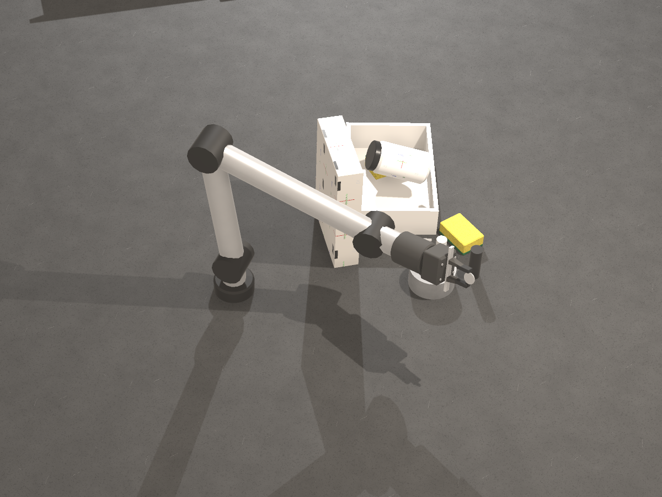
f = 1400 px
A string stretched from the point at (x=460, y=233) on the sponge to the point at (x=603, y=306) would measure 1.2 ft.
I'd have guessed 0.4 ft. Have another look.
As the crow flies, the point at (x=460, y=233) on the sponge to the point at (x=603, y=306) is 1.2 ft.
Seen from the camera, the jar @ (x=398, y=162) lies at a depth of 10.4 ft.
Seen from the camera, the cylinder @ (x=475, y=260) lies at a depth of 10 ft.
